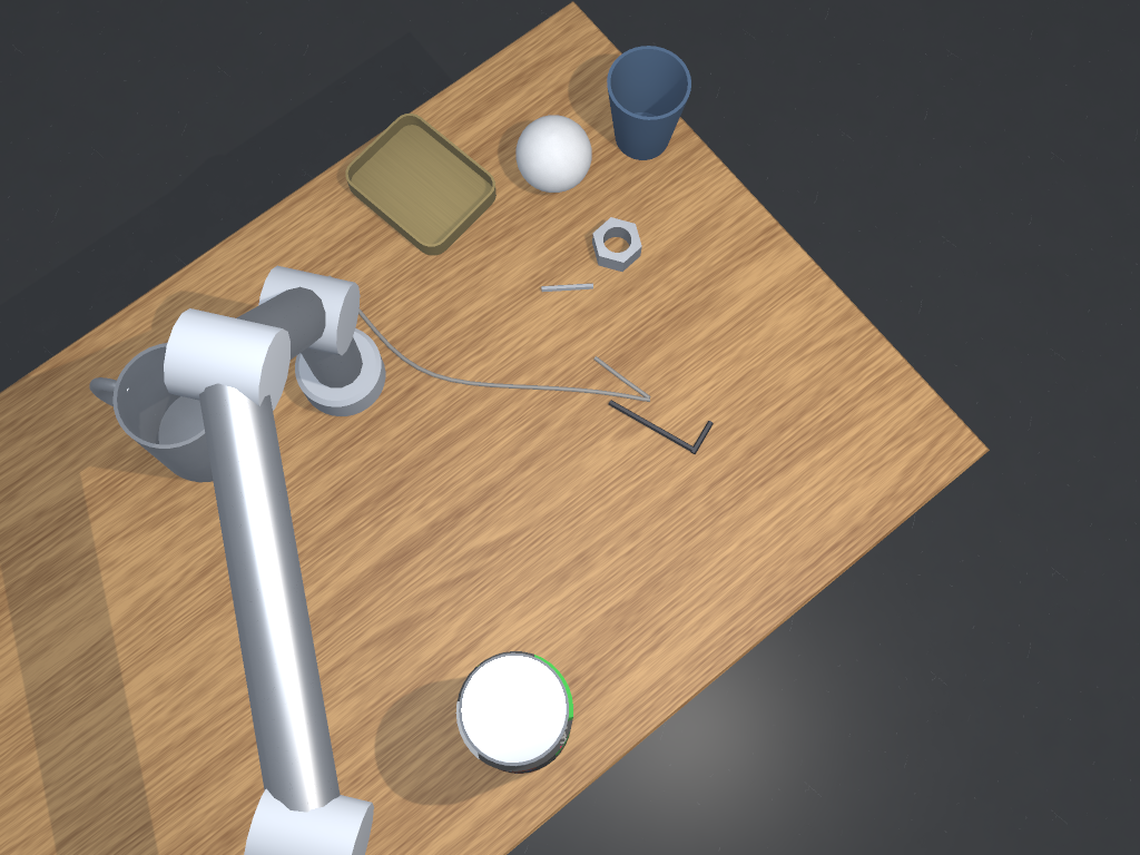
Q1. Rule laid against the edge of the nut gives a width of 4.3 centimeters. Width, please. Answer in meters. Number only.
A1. 0.043

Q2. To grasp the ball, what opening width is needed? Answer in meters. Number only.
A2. 0.065

